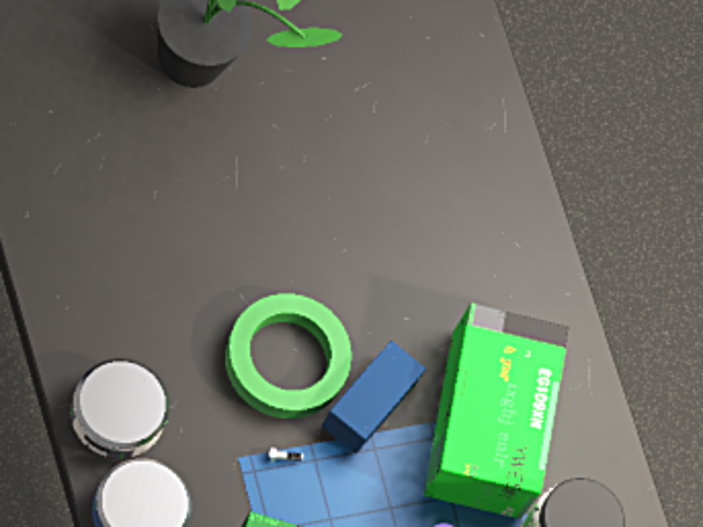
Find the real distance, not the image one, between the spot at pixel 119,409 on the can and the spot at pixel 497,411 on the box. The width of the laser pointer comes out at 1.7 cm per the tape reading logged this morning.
From the spot at pixel 119,409 on the can to the spot at pixel 497,411 on the box it is 34 cm.

